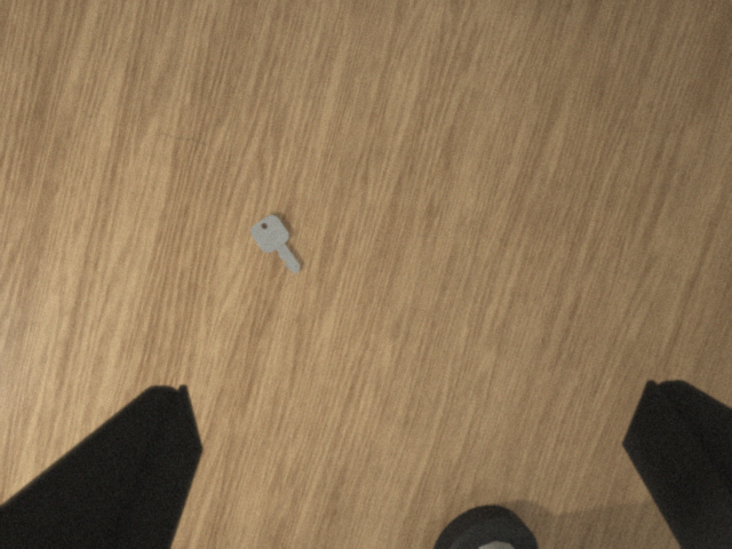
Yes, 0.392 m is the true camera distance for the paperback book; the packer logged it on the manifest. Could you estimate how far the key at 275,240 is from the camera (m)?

0.323 m

